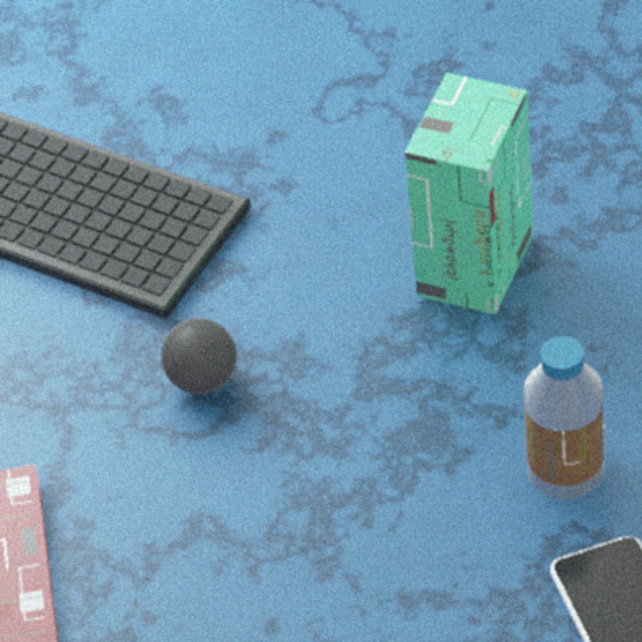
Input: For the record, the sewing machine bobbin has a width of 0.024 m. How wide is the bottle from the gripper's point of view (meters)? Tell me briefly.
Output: Width-wise, the bottle comes in at 0.05 m.
